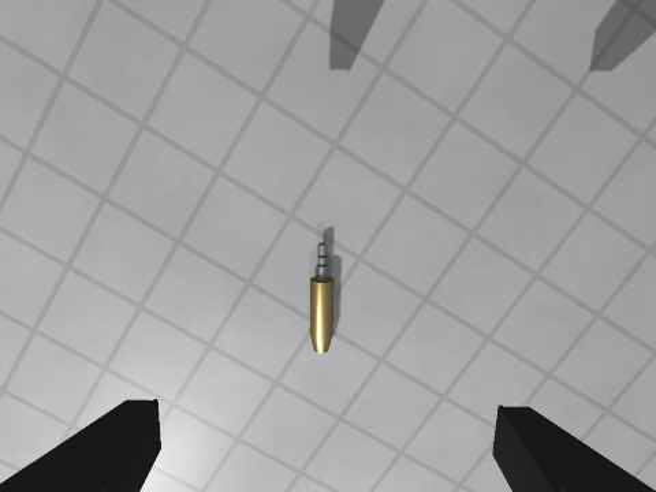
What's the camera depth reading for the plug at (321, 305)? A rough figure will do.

7 inches

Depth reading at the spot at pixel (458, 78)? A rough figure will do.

7 inches

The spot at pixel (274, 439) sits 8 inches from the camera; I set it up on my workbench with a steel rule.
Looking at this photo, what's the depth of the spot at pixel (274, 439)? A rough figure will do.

8 inches

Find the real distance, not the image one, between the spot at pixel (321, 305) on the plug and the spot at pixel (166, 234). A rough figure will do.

3 inches

